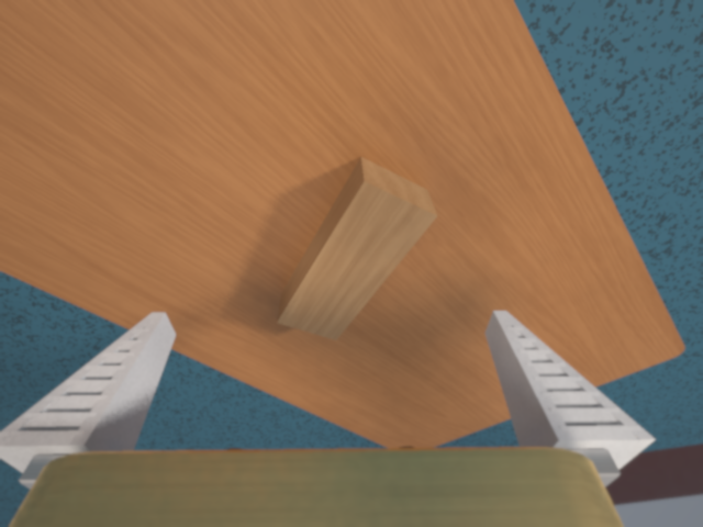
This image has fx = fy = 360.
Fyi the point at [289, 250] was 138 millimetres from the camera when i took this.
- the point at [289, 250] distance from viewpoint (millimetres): 138
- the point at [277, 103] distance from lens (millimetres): 103
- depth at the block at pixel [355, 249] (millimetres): 118
